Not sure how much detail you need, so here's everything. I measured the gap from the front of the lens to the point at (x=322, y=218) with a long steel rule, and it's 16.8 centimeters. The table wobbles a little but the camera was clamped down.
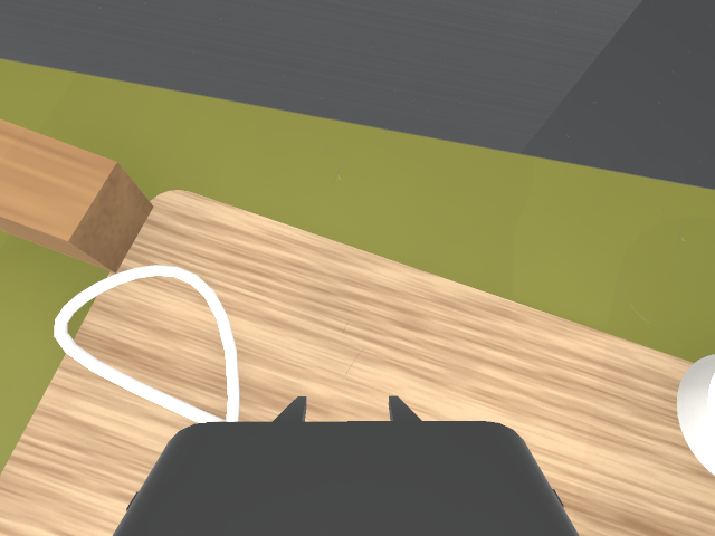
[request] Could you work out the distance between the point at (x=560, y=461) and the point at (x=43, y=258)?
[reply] 19 centimeters
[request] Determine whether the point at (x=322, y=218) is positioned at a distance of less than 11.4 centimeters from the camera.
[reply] nope
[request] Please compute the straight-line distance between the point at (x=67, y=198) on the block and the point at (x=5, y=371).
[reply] 6.3 centimeters
